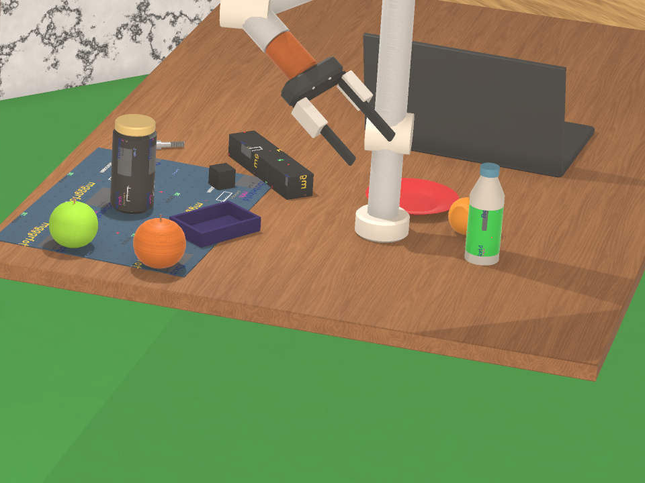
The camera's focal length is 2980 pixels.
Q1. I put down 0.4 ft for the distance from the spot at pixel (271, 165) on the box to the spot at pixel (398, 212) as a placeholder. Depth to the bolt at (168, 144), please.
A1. 16.4 ft

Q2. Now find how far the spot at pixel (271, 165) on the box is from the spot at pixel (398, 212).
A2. 0.9 ft

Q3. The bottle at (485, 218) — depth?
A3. 15.1 ft

